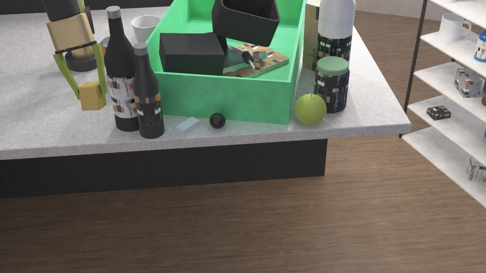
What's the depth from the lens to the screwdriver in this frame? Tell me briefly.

Looks like 144.2 cm.

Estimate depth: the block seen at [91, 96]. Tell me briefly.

About 115.9 cm.

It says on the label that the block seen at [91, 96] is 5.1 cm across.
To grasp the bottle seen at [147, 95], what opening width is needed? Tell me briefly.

5.9 cm wide.

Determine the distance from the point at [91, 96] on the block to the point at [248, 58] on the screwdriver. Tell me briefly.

I get 45 cm.

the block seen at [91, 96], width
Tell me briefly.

5.1 cm wide.

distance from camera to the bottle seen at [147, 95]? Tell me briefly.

The camera is 126 cm from the bottle seen at [147, 95].

